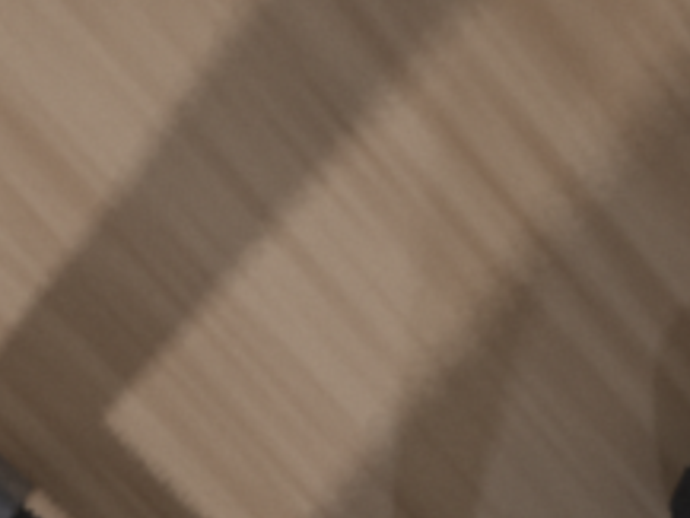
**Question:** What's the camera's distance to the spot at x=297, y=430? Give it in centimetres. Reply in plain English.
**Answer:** The camera is 11.8 centimetres from the spot at x=297, y=430.

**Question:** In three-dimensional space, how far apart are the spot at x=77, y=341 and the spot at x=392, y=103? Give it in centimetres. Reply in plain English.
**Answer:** It comes to 4.8 centimetres.

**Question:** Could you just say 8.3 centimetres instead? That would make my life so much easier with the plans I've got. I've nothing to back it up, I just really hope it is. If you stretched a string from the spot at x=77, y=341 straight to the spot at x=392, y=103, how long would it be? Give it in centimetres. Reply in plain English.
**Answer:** Around 4.8 centimetres.

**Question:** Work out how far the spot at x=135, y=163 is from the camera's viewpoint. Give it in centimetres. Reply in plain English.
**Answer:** Around 11.1 centimetres.

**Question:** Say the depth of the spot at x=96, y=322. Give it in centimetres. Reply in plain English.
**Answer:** I'd estimate 11.4 centimetres.

